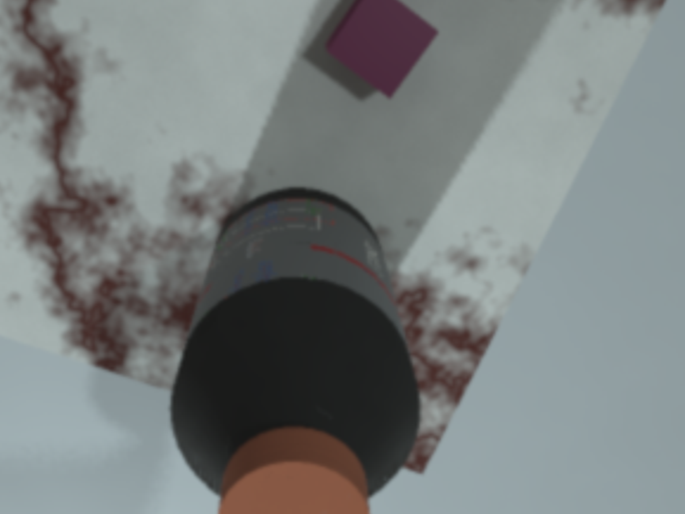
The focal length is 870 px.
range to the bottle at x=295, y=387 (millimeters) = 182
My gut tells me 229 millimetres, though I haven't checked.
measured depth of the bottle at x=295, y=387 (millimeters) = 182
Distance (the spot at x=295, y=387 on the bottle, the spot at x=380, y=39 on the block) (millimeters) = 120
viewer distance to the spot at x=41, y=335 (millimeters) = 308
